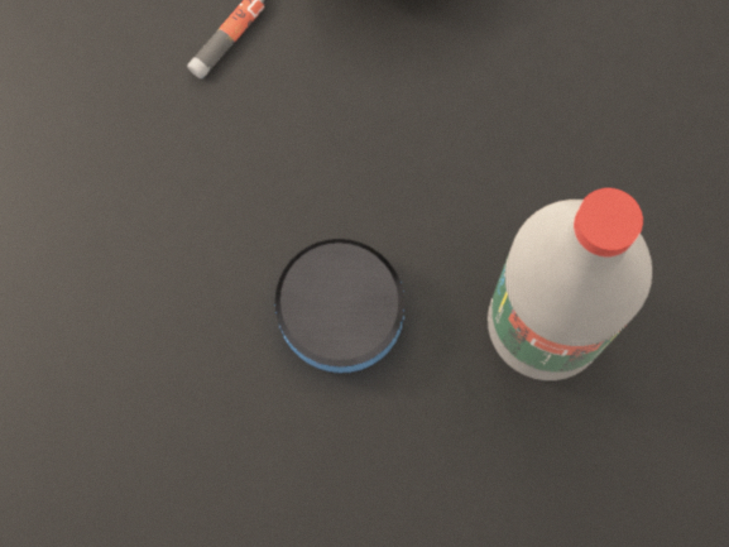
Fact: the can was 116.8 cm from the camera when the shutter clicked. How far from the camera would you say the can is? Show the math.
Distance from the camera = 116.8 cm (as stated)
So the depth is 116.8 cm.
